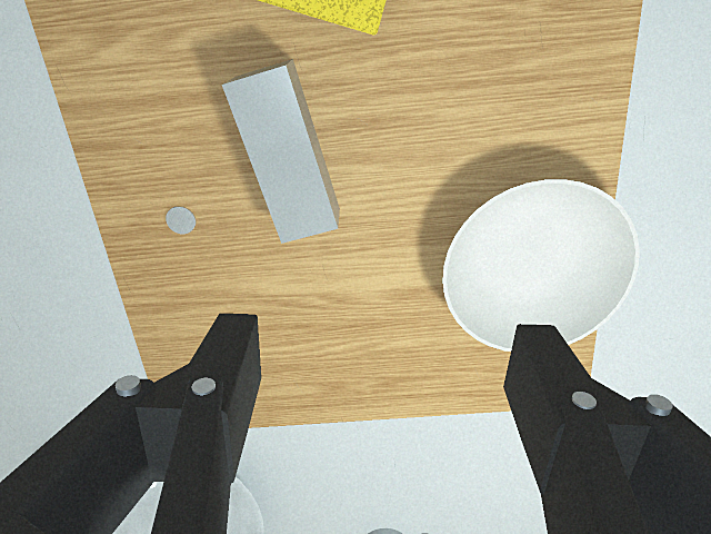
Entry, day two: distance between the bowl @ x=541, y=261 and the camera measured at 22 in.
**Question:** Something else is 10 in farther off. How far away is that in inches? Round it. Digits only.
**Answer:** 32

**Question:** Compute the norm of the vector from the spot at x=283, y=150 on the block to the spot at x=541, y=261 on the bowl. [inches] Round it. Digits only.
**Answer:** 12

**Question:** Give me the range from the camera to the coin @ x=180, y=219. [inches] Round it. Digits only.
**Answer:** 21

